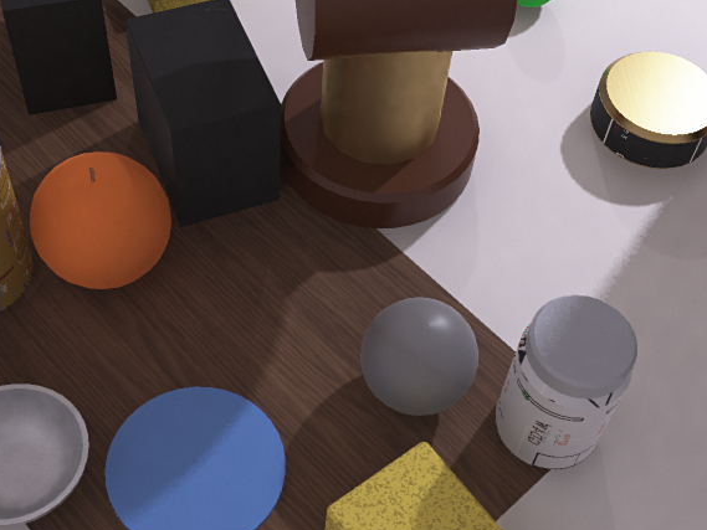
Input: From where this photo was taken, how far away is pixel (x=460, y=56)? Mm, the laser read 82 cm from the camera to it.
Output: 82 cm.
